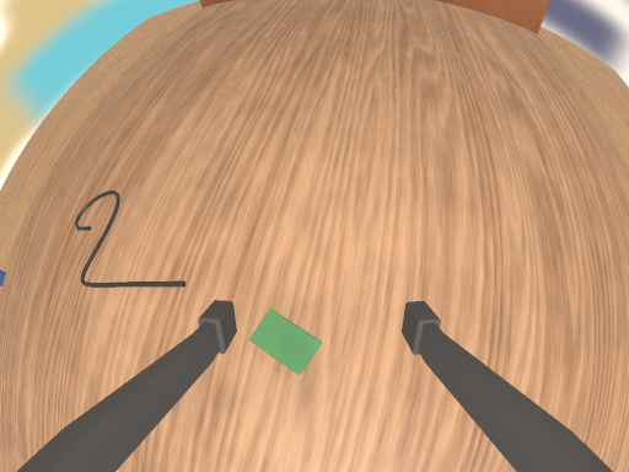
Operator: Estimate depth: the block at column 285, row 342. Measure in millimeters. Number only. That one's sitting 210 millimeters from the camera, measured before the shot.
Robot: 210
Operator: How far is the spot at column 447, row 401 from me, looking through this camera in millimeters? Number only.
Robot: 191
